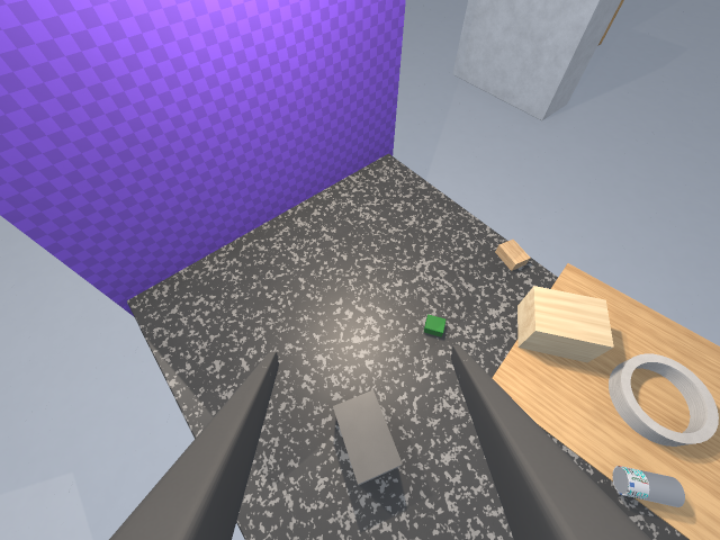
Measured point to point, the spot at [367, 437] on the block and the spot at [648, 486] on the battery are 27.6 cm apart.
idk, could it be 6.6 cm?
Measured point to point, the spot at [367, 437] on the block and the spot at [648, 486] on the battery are 27.6 cm apart.
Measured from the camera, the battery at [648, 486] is 32.7 cm away.
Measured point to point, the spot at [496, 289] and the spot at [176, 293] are 45.9 cm apart.
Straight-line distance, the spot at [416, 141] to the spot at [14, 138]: 184.8 cm.
